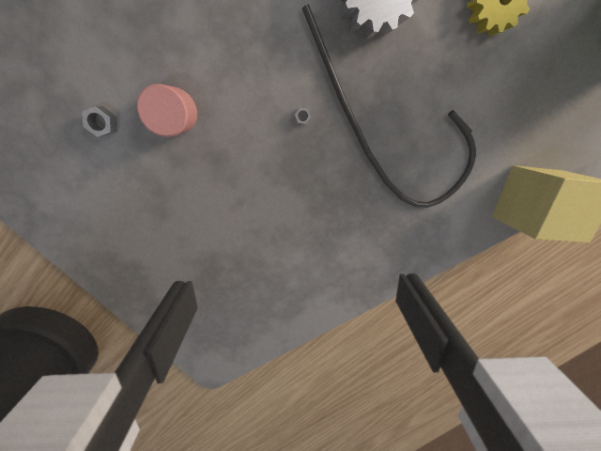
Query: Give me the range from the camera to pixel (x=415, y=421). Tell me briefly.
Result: Close to 33.6 centimeters.
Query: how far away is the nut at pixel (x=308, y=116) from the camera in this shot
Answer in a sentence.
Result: The nut at pixel (x=308, y=116) sits about 18.1 centimeters away.
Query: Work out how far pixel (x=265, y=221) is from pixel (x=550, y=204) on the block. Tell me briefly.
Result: 19.6 centimeters
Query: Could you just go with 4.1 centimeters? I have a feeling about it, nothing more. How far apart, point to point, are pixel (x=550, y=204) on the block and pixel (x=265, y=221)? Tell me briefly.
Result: About 19.6 centimeters, straight-line.
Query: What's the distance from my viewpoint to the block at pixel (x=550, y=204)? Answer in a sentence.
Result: It's about 17.9 centimeters away.
